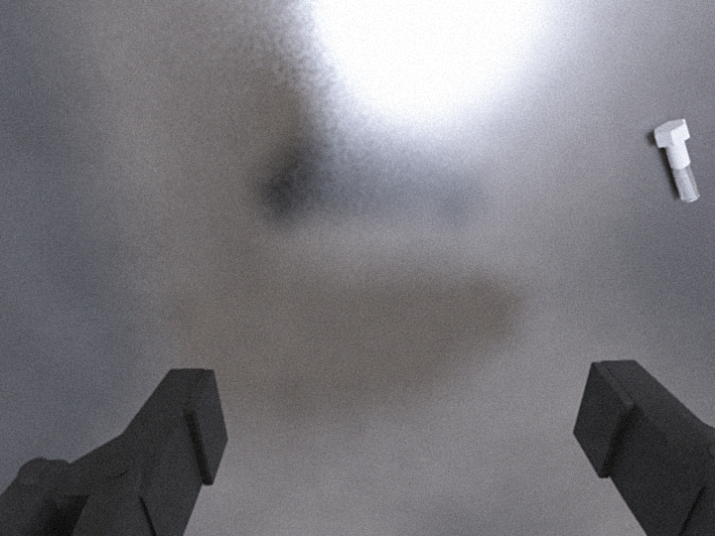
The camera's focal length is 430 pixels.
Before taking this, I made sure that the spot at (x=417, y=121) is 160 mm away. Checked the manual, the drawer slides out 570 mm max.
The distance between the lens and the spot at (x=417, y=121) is 160 mm.
